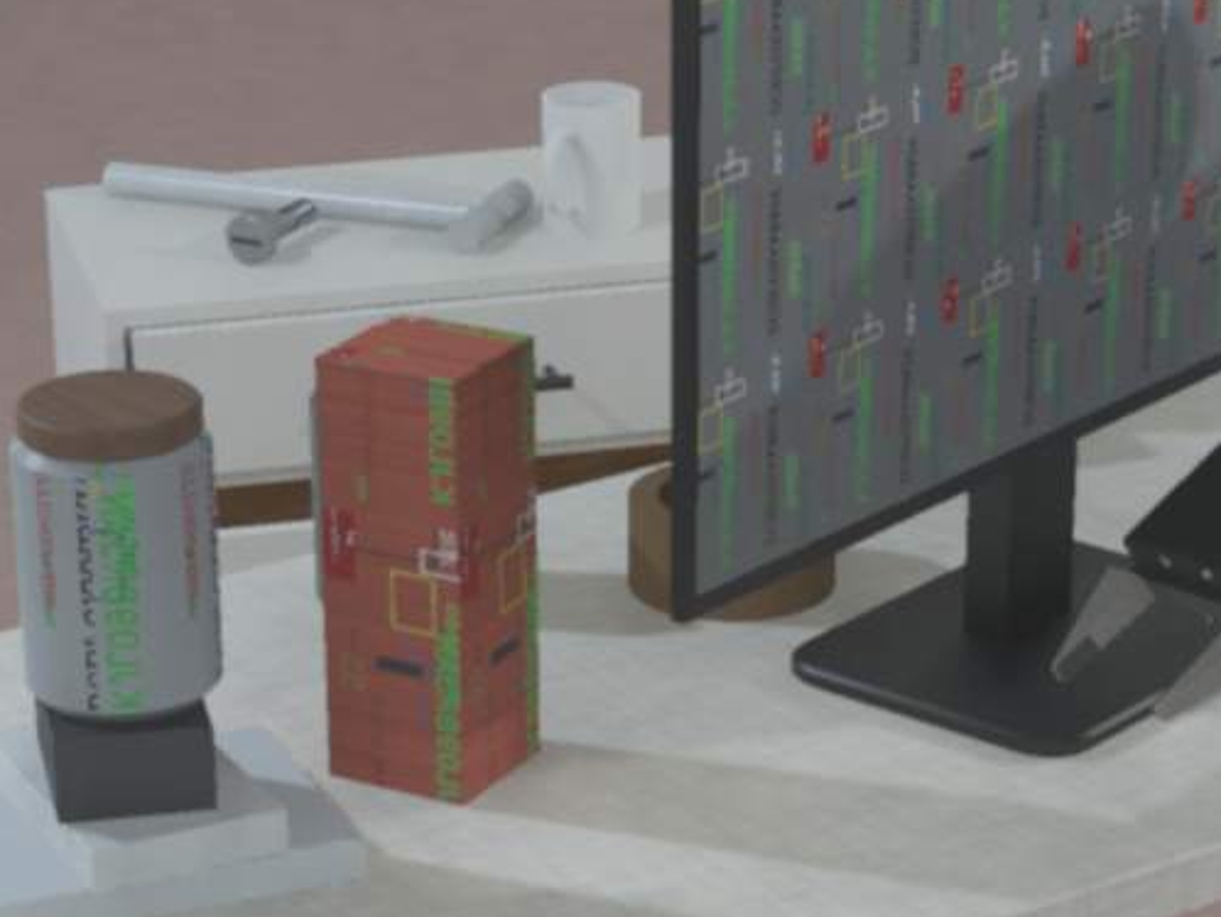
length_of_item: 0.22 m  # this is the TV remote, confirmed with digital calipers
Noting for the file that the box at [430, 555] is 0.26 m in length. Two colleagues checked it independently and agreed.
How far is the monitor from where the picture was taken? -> 2.32 m
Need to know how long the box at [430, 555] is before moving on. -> 0.26 m
